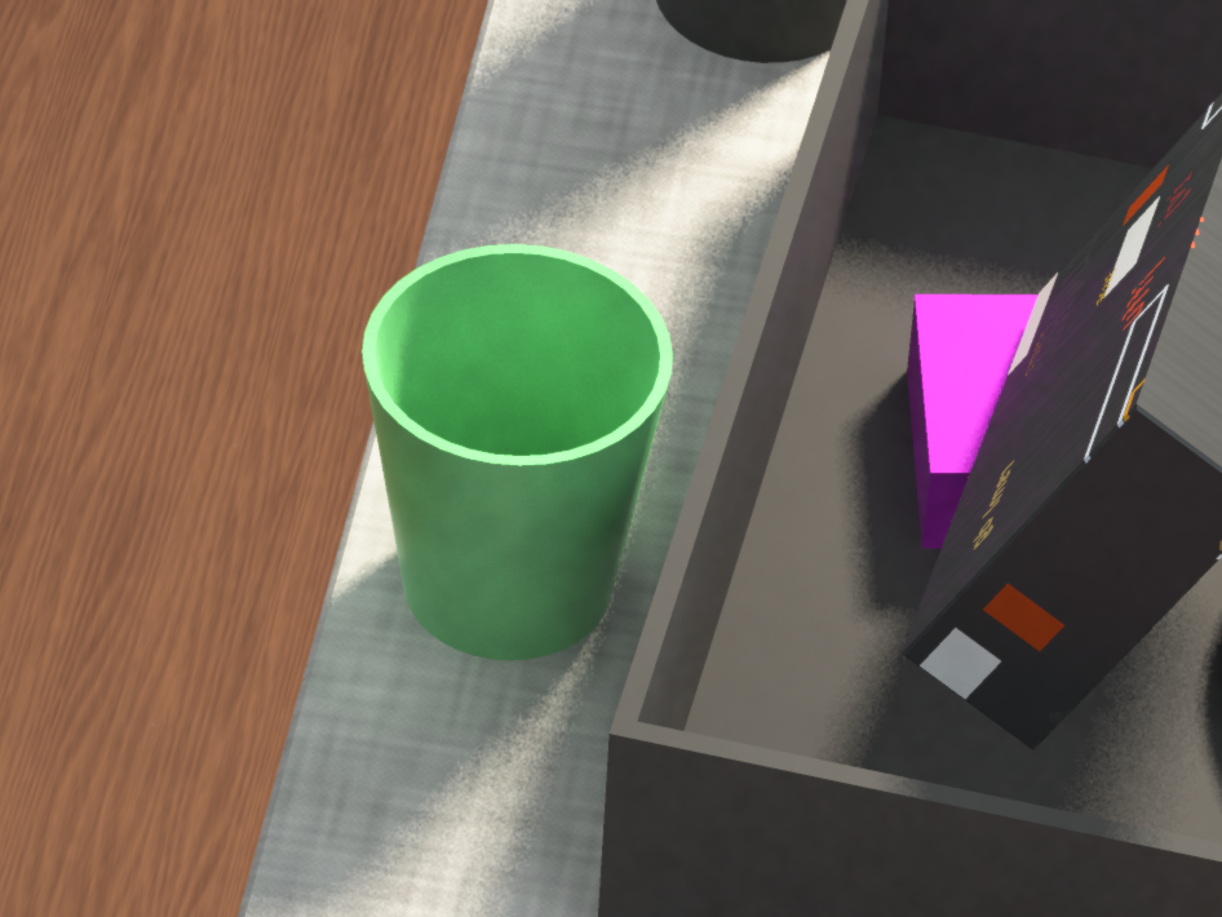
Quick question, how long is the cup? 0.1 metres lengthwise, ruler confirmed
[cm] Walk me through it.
Physical size = 10.0 cm (as stated)
So the length is 10.0 cm.
